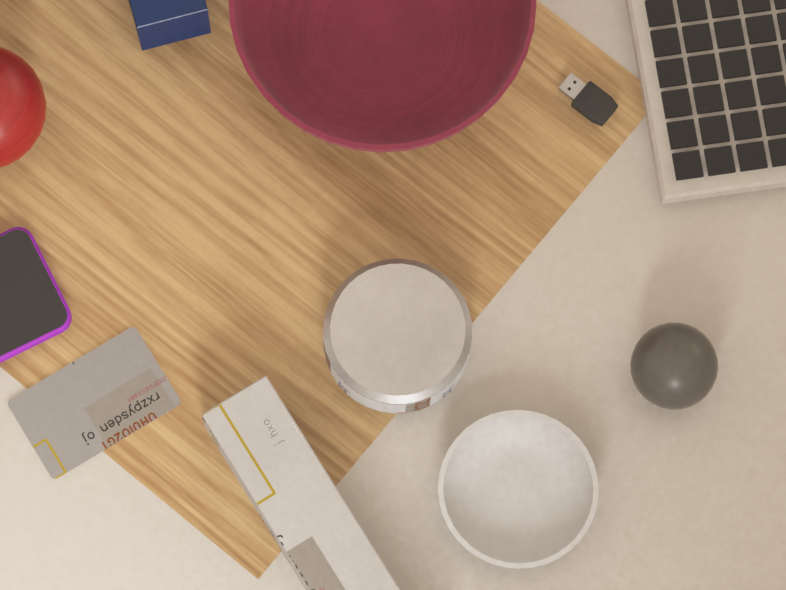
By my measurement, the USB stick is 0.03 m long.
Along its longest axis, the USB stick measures 0.03 m.
